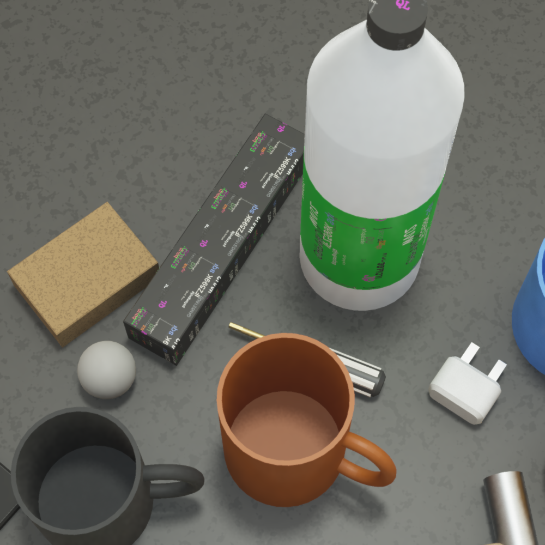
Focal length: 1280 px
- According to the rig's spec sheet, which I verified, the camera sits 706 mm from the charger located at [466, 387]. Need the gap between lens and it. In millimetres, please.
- 706 mm
